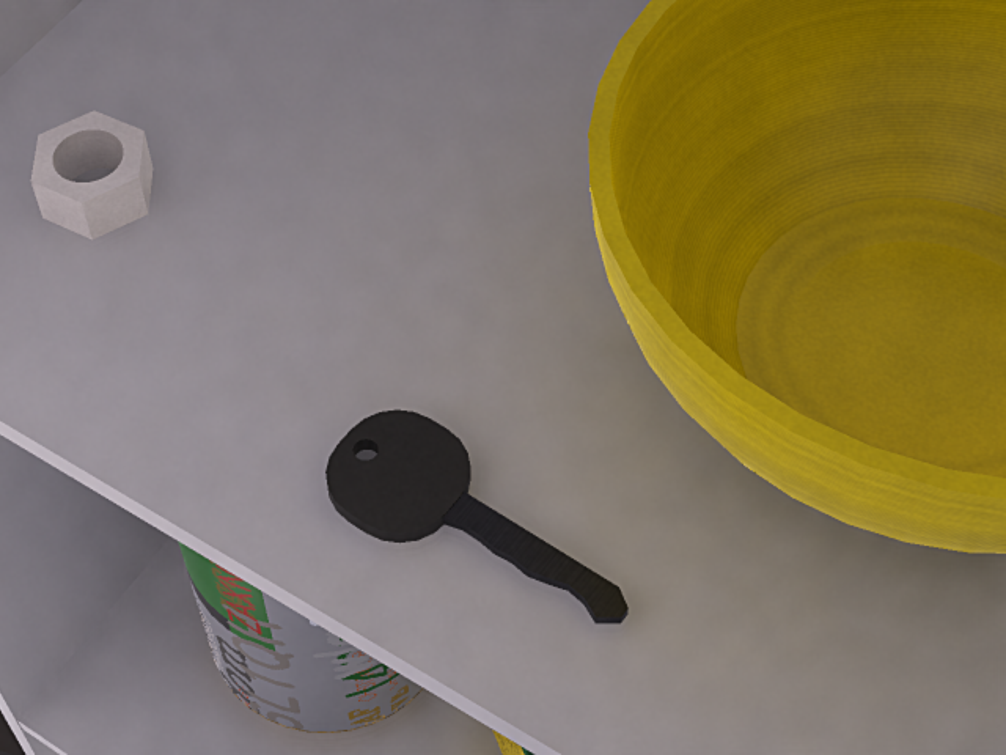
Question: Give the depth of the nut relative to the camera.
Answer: ~30.4 cm.

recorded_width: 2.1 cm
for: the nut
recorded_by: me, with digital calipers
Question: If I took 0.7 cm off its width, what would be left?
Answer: 1.4 cm.

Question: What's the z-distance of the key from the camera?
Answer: ~25.3 cm.

